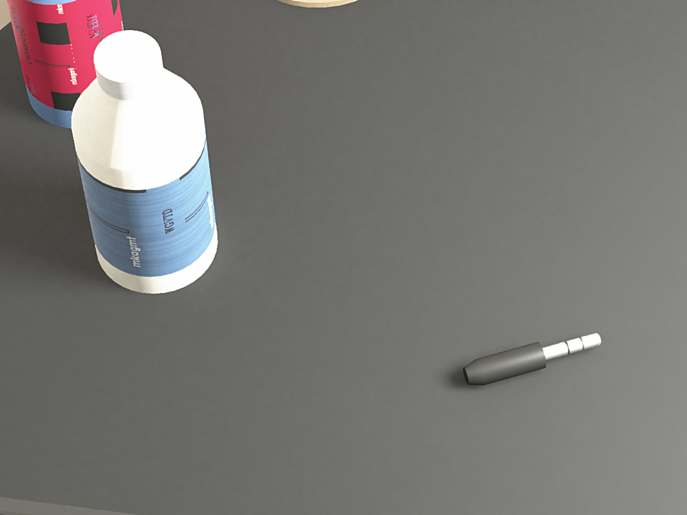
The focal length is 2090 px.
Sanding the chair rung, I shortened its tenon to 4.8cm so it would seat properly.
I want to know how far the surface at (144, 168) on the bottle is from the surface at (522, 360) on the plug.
20.4cm
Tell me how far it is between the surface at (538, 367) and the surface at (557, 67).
19.3cm
